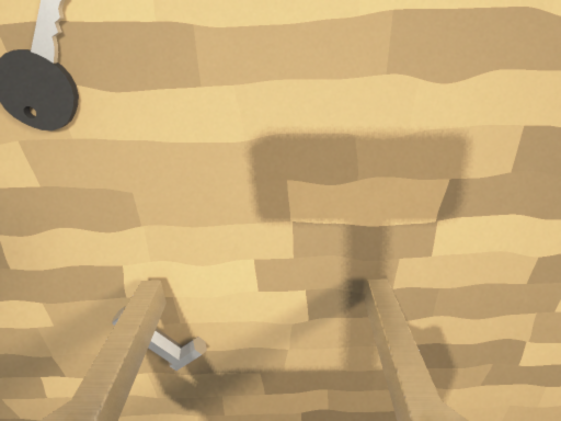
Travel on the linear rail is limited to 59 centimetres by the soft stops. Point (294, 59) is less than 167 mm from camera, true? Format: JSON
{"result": true}
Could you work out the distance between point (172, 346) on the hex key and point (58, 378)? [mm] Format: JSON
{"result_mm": 73}
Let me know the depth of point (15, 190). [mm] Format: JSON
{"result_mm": 129}
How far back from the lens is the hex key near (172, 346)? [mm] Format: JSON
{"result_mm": 163}
